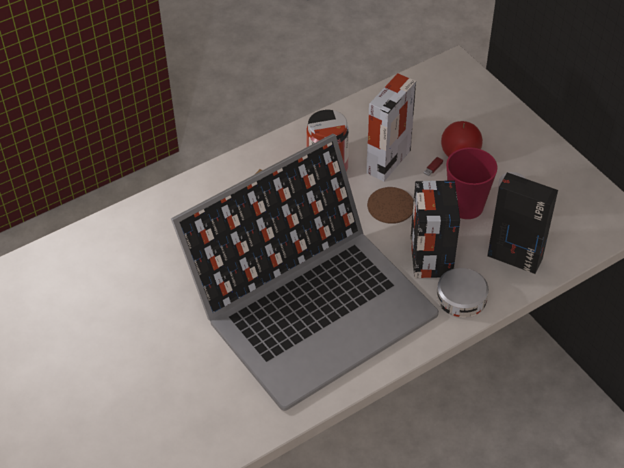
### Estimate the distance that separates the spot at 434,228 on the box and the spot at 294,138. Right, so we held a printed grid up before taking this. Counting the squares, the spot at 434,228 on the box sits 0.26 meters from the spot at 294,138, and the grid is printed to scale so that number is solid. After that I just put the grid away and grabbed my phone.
That's given as 0.26 meters.

